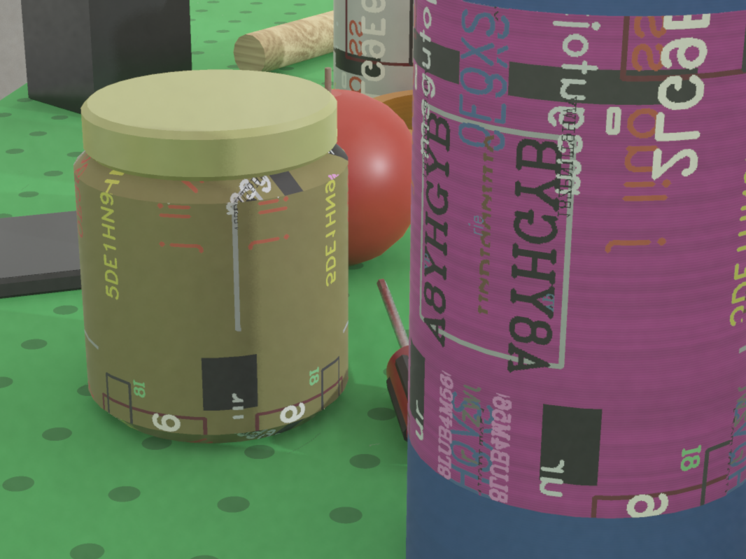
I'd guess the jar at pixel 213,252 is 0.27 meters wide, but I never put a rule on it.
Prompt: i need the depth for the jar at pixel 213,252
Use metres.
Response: 0.443

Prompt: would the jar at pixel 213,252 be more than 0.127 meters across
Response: No

